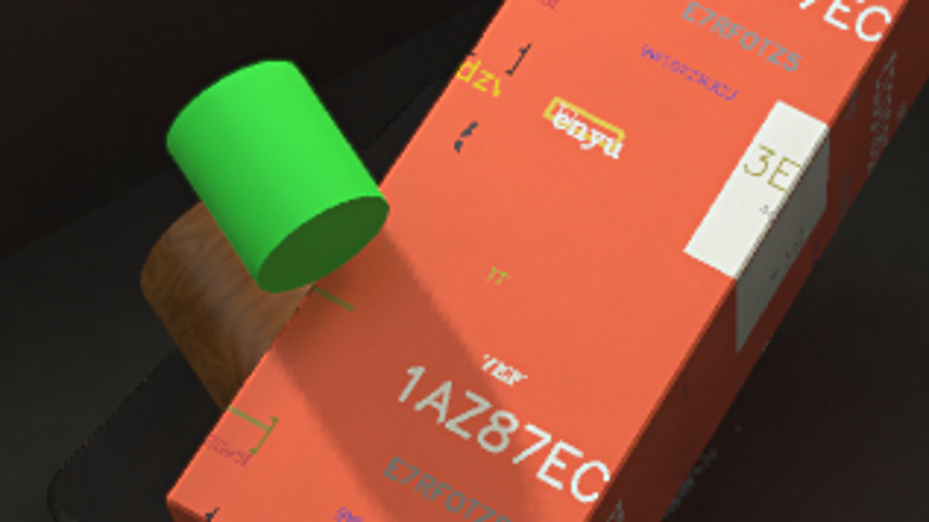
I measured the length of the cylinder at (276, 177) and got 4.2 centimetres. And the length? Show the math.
Actual span = 4.2 cm (as stated)
There's nothing to calculate: the length is 4.2 cm.
